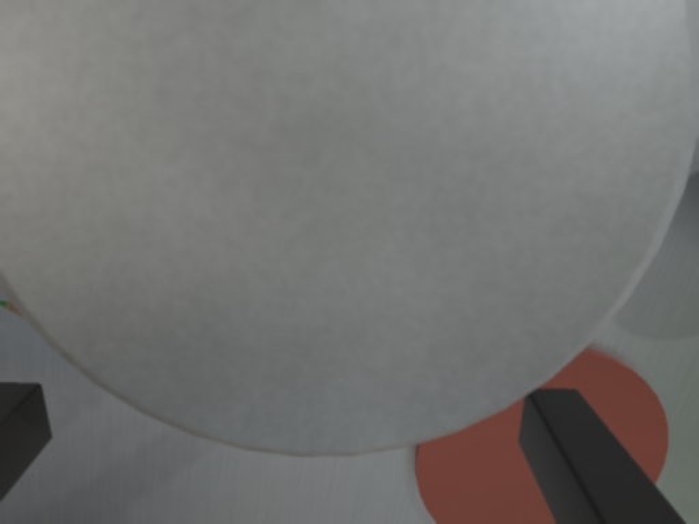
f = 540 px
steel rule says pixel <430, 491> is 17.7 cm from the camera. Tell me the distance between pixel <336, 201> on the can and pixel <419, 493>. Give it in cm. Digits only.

15.8

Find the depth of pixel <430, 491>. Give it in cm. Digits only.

17.7

